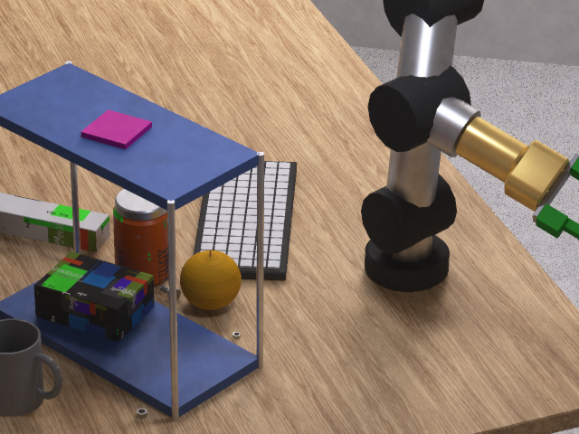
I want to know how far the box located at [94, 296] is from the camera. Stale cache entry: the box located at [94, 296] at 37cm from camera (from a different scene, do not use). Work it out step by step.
Physical size ≈ 14.7 cm
Edge pixels: (40, 280), (147, 312)
Apparent size = √((147 - 40)² + (312 - 280)²) = 112 px
Focal length ≈ 2340 px
Distance from the camera = focal length × physical size / apparent size = 2340 × 14.7 / 112 = 307.1 cm
